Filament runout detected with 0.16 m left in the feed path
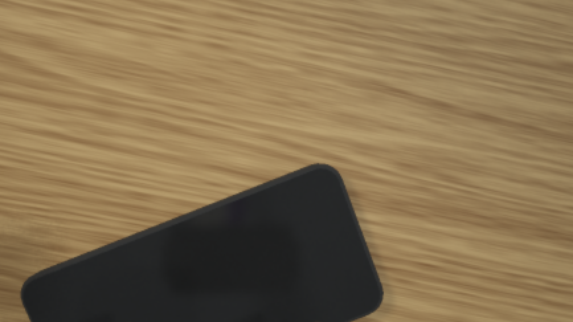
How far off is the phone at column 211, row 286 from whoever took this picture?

0.166 m.

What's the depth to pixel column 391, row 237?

0.182 m.

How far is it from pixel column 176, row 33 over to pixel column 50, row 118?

0.064 m.

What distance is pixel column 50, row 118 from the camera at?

0.166 m.

